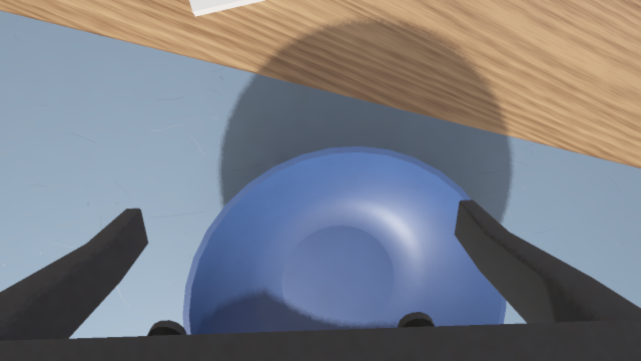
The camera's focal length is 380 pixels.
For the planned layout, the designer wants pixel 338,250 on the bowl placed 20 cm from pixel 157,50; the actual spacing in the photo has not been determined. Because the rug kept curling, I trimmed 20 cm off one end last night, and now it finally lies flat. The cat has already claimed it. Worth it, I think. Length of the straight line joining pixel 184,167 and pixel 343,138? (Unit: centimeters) Straight line: 9.7 cm.
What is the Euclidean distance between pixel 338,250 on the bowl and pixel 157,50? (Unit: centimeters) ~15.9 cm
